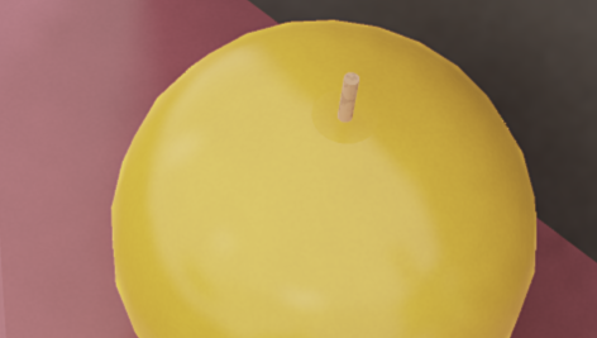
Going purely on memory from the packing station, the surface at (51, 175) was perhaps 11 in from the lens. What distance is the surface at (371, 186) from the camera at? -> 9.6 in
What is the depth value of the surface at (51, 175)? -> 12.7 in
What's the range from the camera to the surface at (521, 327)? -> 12.3 in
